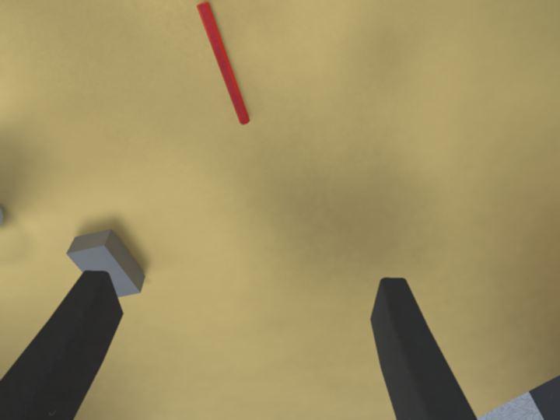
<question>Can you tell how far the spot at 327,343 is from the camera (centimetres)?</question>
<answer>Somewhere near 47.1 cm.</answer>
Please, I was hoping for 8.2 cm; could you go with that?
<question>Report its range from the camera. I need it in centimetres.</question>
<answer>Estimated at 47.1 cm.</answer>
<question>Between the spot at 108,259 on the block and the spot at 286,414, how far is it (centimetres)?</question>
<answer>41.2 cm</answer>
